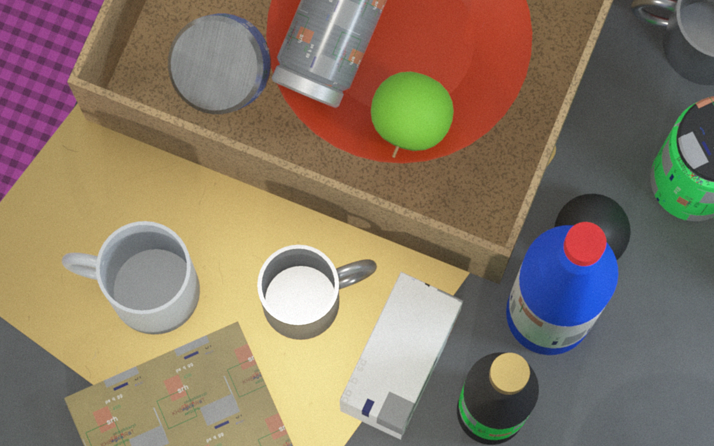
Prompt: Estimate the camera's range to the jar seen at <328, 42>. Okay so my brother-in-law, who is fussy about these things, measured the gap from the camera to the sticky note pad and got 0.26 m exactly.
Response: about 1.71 m

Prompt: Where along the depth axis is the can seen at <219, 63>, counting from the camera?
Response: about 1.75 m

